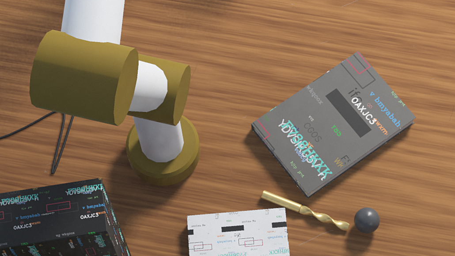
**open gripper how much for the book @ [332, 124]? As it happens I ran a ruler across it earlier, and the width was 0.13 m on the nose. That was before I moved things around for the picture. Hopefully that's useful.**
0.13 m

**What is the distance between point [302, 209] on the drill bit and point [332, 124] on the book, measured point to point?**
0.13 m

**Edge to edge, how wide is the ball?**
0.03 m

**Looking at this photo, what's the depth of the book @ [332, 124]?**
1.52 m

